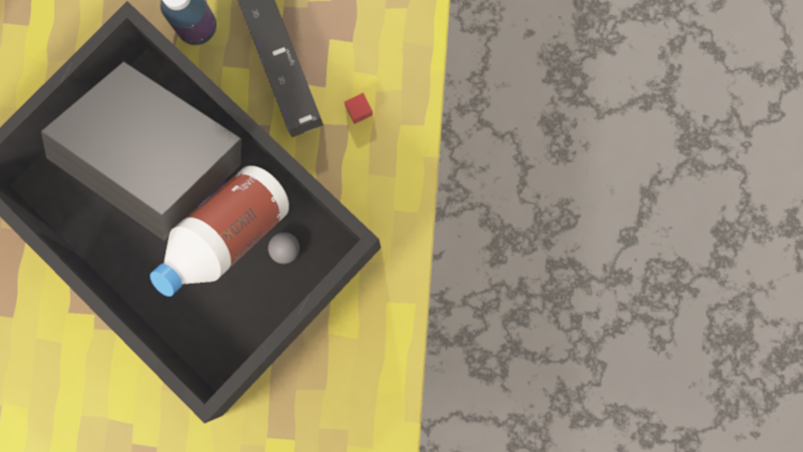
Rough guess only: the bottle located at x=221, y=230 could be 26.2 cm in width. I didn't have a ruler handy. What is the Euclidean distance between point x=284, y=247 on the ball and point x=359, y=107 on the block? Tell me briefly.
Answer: Approximately 18.3 cm.
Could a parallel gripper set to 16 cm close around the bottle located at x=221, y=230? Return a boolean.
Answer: true
